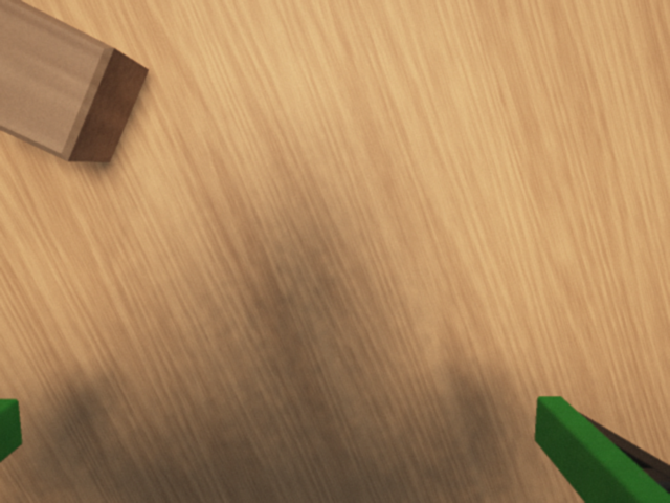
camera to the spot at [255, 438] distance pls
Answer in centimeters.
16 centimeters
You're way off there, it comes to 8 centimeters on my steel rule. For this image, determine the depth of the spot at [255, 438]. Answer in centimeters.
8 centimeters
